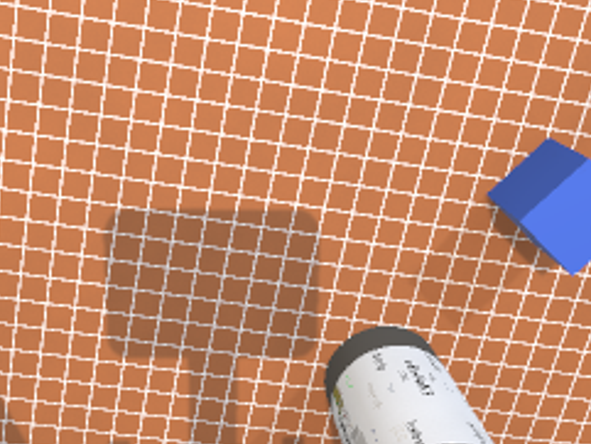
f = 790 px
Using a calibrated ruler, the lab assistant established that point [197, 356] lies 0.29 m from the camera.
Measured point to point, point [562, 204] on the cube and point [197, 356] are 0.135 m apart.
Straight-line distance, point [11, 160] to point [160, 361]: 0.091 m.
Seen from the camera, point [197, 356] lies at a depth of 0.29 m.
